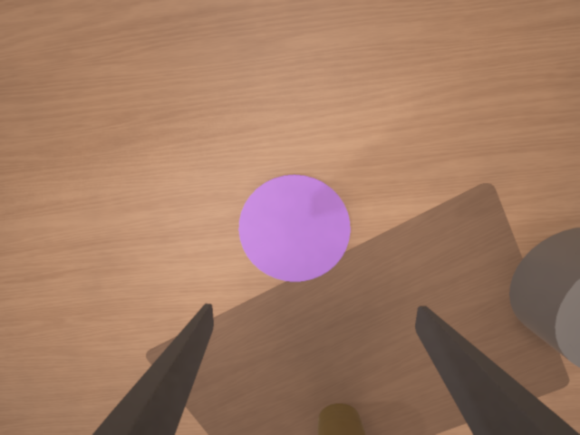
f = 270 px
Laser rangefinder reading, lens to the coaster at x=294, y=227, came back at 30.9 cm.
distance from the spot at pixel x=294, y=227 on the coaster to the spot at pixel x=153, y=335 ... 24.3 cm
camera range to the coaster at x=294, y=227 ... 30.9 cm
